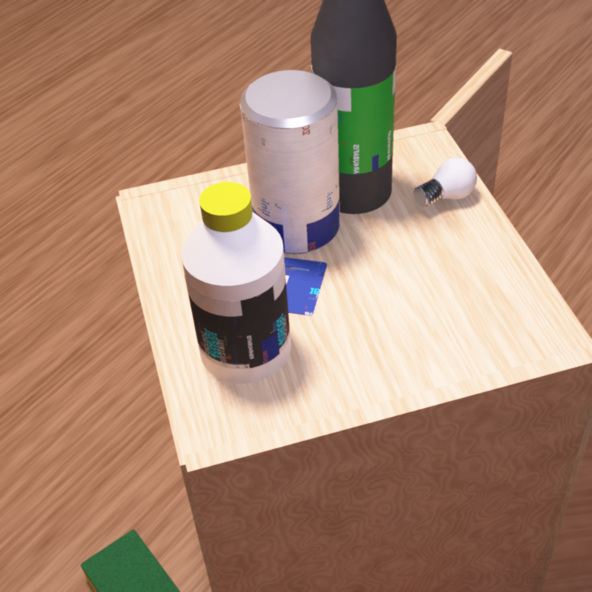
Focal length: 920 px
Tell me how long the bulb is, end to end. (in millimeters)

48 mm or so.

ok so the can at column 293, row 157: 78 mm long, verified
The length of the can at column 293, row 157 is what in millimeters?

78 mm end to end.

